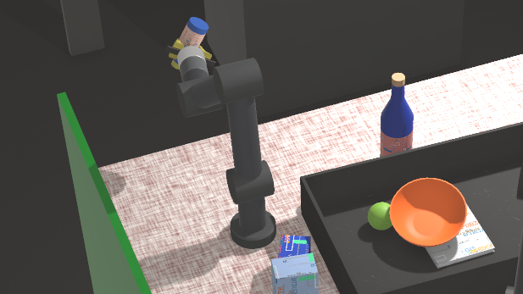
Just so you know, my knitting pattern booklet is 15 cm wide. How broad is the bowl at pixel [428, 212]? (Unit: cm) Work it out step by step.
Distance from the camera ≈ 335.6 cm
Opposite edges: (390, 212), (466, 212)
Size in pixels = 466 - 390 = 76 px
Focal length ≈ 1470 px
Physical size = distance from the camera × size in pixels / focal length = 335.6 × 76 / 1470 = 17.4 cm
